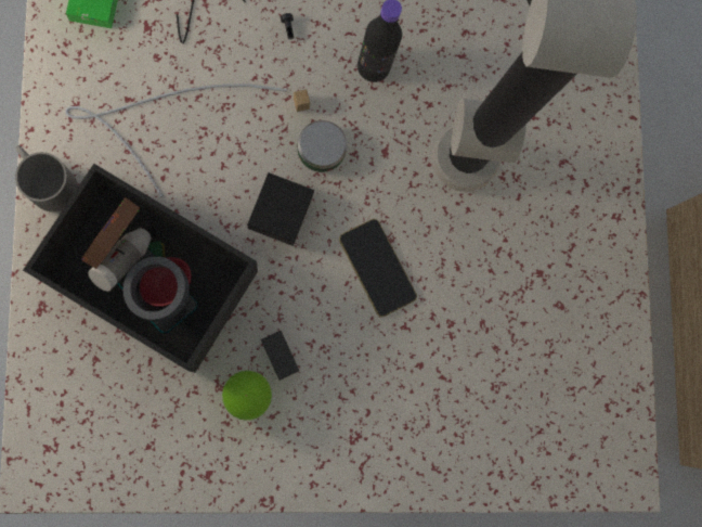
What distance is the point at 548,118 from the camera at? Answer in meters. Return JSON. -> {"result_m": 1.54}
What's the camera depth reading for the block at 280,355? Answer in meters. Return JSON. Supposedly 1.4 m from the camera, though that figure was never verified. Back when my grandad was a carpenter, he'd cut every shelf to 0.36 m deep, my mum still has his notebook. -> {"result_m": 1.41}
